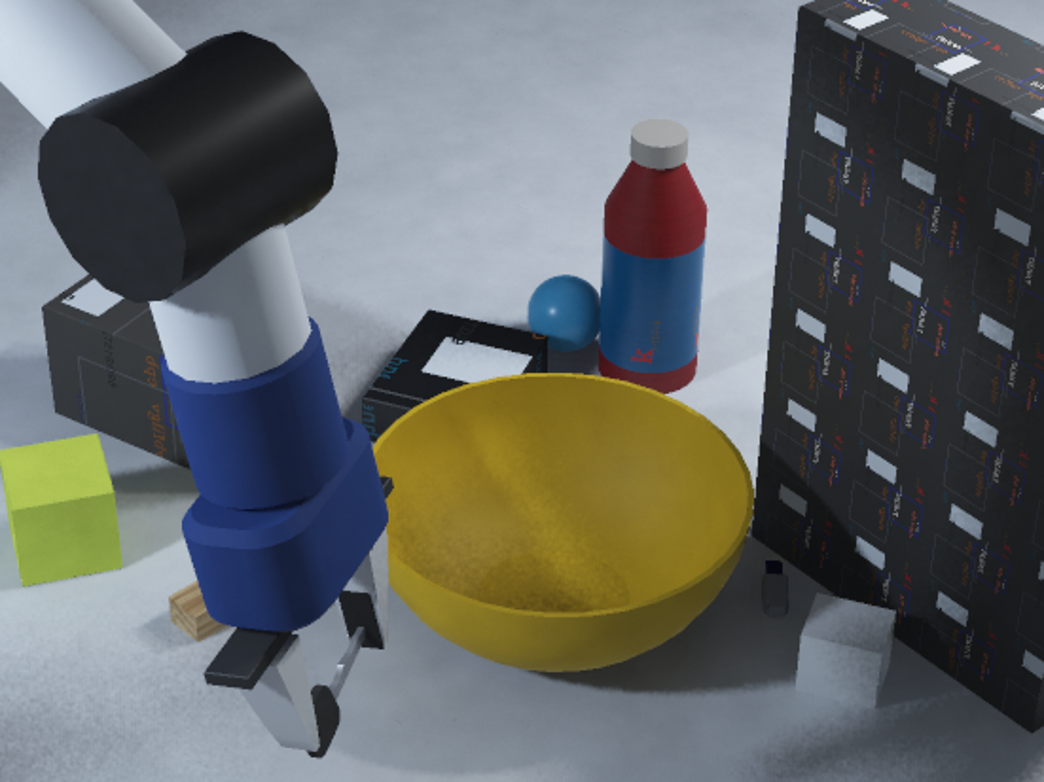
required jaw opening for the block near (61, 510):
5.1 cm
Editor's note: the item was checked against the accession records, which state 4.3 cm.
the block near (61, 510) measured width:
4.3 cm
